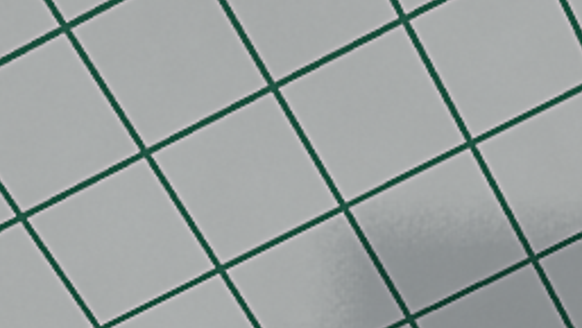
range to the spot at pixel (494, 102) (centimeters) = 21.1
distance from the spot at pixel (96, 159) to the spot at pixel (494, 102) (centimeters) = 7.9
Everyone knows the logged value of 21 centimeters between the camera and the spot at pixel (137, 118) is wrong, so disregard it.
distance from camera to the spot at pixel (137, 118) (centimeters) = 21.7
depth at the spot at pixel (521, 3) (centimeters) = 20.4
